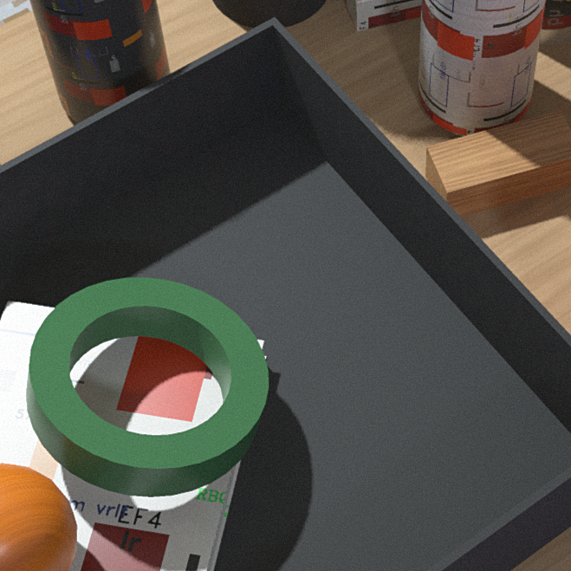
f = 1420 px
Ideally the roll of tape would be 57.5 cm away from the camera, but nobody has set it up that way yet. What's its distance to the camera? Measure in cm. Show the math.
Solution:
True size: about 11.0 cm
Edges: (28, 374), (265, 400)
Size in the image = sqrt((265 - 28)^2 + (400 - 374)^2) = 238 px
Depth = focal length * true size / size in the image = 1420 * 11.0 / 238 = 65.6 cm
